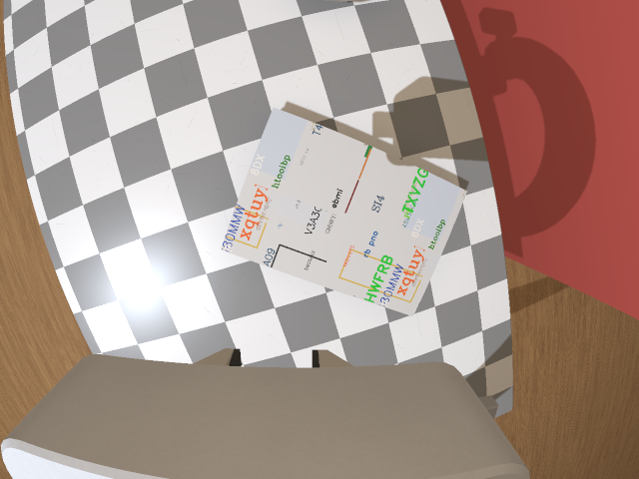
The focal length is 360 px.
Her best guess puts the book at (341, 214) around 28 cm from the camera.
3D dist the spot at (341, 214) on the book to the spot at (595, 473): 278 cm.
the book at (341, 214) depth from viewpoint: 32.8 cm.
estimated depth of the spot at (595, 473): 155.9 cm.
